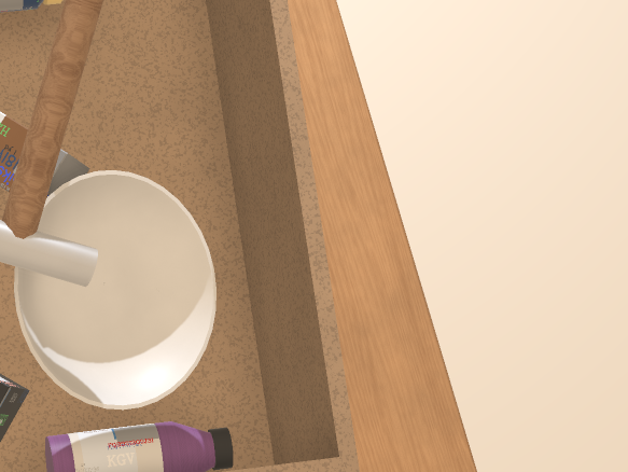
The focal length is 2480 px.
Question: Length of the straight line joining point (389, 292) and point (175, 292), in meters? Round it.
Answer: 0.2

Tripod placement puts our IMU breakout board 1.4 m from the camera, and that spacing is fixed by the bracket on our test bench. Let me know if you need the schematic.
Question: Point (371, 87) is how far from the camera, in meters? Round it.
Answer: 2.6

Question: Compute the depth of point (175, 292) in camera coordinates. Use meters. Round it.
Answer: 1.8

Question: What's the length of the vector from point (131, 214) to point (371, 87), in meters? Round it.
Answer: 0.9

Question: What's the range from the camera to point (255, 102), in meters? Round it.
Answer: 1.8

